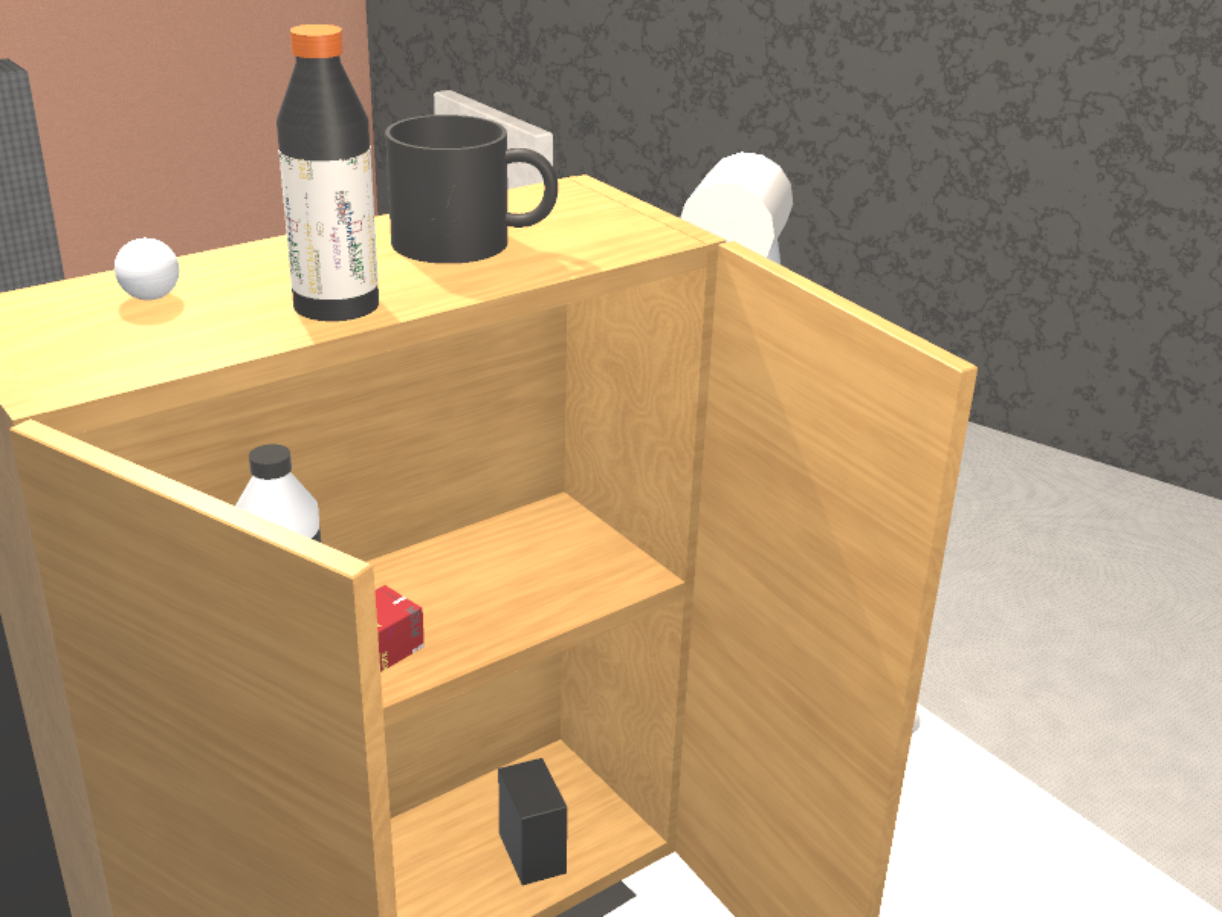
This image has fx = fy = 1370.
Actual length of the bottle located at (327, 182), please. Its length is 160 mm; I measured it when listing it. You said it's 160 mm.
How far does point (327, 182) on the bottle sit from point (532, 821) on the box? I get 570 mm.
